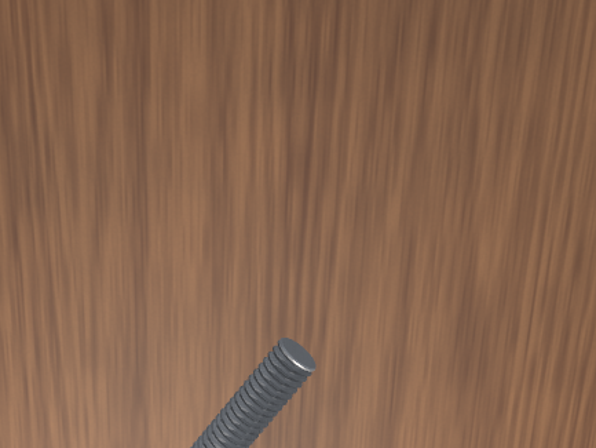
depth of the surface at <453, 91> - 5.7 inches
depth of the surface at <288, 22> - 5.5 inches
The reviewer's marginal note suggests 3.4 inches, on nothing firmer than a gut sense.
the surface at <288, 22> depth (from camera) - 5.5 inches
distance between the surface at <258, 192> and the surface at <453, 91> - 2.2 inches
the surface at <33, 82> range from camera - 5.6 inches
